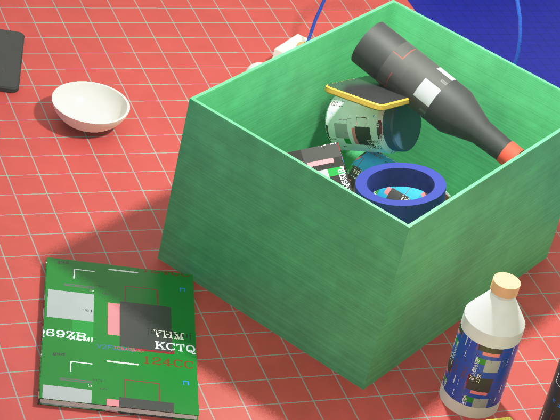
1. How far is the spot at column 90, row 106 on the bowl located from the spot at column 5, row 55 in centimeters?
15 centimetres.
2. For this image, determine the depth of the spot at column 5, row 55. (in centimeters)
259 centimetres.
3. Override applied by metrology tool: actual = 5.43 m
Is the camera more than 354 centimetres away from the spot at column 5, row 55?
Yes.
